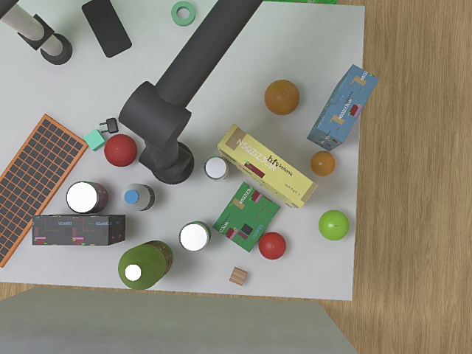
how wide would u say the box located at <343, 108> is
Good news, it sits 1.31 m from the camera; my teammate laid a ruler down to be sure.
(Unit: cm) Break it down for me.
Distance from the camera ~ 131.0 cm (as stated)
Opposite edges: (328, 100), (357, 117)
Span in pixels = sqrt((357 - 328)**2 + (117 - 100)**2) = 34 px
Focal length ~ 640 px
Real span = distance from the camera * span in pixels / focal length = 131.0 * 34 / 640 = 7.0 cm
